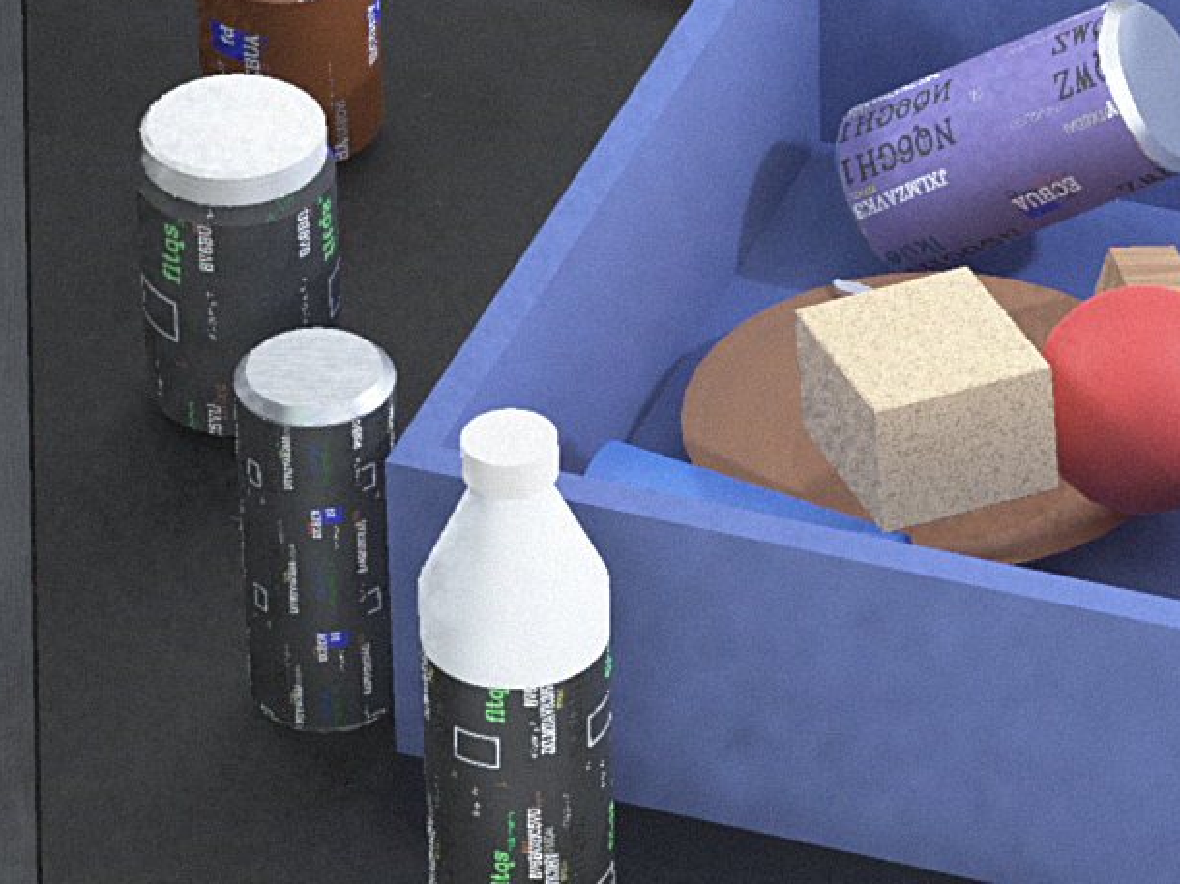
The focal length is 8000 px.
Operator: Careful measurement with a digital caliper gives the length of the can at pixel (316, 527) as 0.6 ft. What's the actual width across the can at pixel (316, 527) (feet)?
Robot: approximately 0.2 ft
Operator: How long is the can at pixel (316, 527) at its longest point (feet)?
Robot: 0.6 ft
